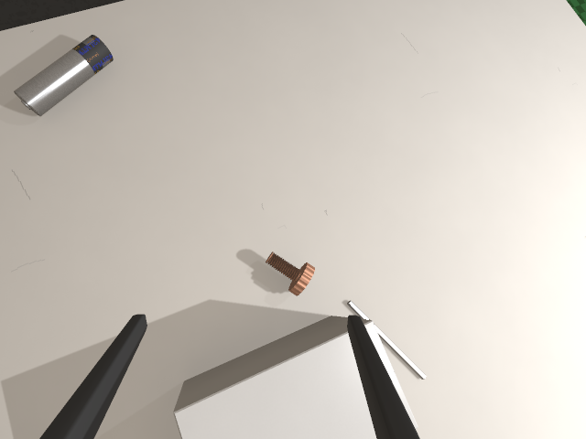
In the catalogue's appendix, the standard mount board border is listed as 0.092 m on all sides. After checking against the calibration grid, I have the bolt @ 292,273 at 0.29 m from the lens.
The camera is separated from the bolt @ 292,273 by 0.29 m.
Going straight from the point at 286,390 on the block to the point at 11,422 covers 0.213 m.
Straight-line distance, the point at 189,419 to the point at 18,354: 0.163 m.
